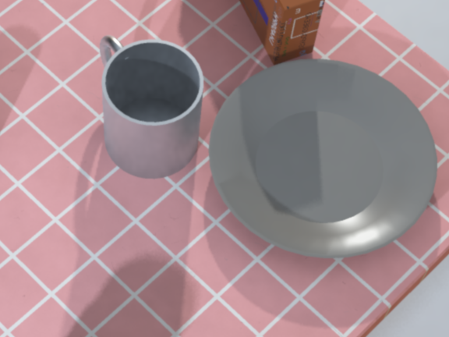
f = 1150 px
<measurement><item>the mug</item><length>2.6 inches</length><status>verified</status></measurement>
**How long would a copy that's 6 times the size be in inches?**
15.6 inches

